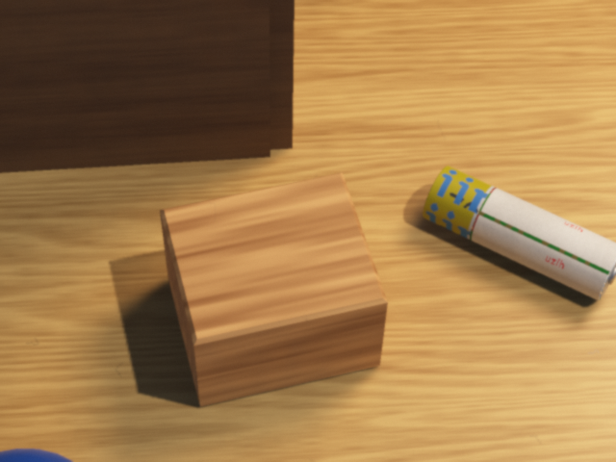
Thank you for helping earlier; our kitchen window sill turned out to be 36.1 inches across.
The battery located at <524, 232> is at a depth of 19.2 inches.
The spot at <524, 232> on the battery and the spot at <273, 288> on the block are 3.9 inches apart.
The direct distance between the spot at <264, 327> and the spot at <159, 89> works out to 4.1 inches.
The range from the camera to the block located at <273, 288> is 17.5 inches.
